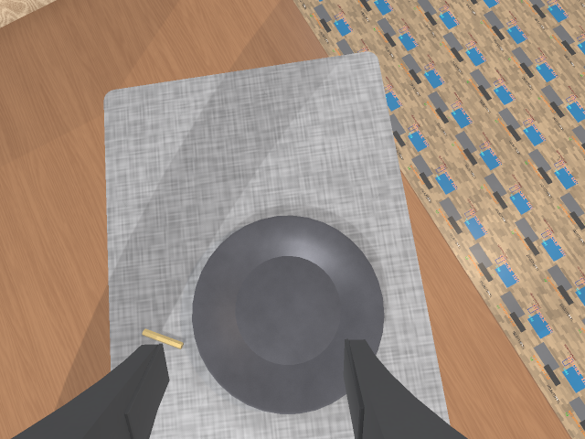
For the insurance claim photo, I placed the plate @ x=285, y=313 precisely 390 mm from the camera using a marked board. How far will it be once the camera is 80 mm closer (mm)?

310 mm

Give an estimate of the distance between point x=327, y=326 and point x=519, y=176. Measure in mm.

1267 mm

